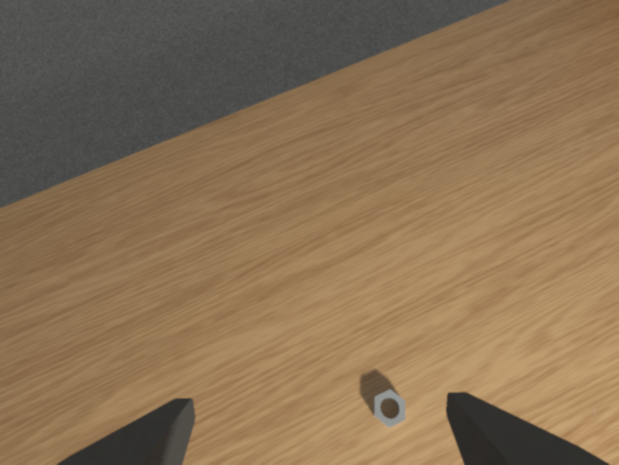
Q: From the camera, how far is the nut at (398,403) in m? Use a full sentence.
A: The distance from the camera to the nut at (398,403) is 0.36 metres.
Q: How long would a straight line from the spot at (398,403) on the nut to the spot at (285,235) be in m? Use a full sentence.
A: A straight line from the spot at (398,403) on the nut to the spot at (285,235) would be 0.26 metres long.
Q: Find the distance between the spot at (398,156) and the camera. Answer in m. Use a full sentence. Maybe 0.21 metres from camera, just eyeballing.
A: Seen from the camera, the spot at (398,156) lies at a depth of 0.55 metres.
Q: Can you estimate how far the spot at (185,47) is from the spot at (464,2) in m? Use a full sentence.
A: The 3D distance between the spot at (464,2) and the spot at (185,47) comes to 1.86 metres.
